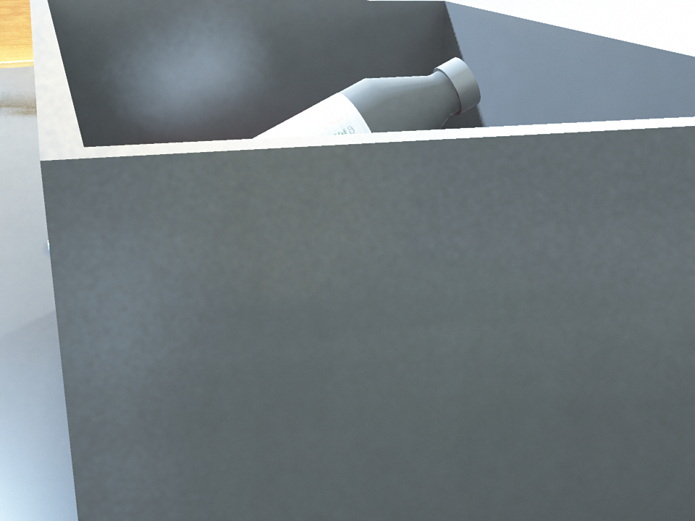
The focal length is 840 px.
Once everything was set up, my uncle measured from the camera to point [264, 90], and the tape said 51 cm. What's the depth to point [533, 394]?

about 22.8 cm

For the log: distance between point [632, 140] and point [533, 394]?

about 7.2 cm

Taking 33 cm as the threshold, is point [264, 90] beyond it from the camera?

yes

